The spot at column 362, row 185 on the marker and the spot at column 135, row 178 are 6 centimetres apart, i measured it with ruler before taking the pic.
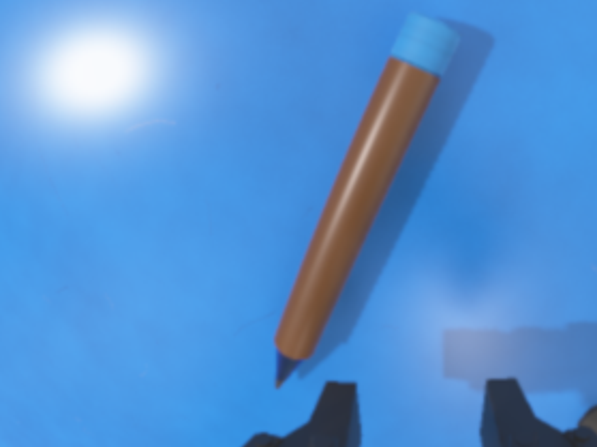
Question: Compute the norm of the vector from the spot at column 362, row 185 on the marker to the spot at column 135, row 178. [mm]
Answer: 60 millimeters.

